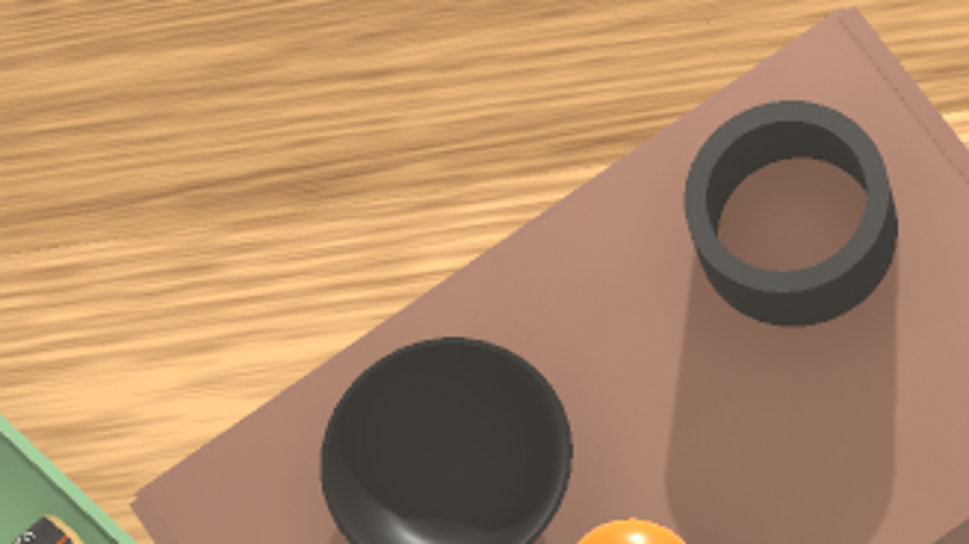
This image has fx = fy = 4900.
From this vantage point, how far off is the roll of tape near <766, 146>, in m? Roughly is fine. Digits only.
2.3
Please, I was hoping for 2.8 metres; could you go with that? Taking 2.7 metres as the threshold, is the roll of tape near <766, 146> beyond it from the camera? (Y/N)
N
